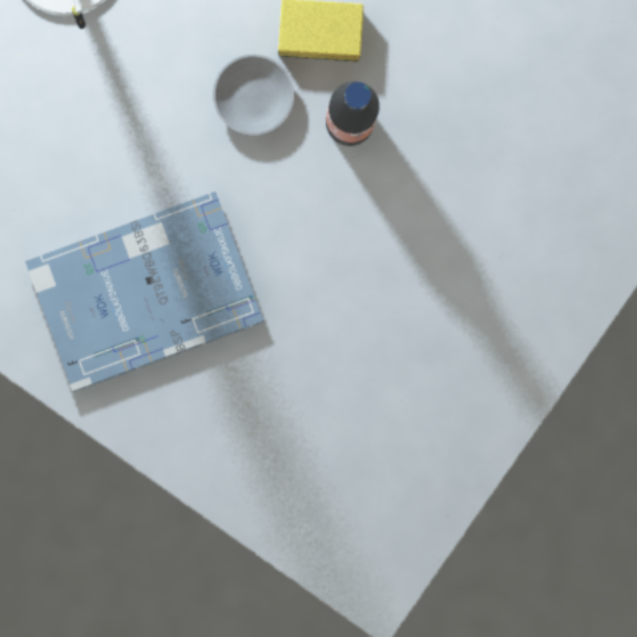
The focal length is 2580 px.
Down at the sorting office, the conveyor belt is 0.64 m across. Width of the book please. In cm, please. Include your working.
Depth ≈ 315.4 cm
Endpoints: (120, 226), (168, 357)
Size in pixels = √((168 - 120)² + (357 - 226)²) = 140 px
Real size = depth × size in pixels / focal length = 315.4 × 140 / 2580 = 17.1 cm
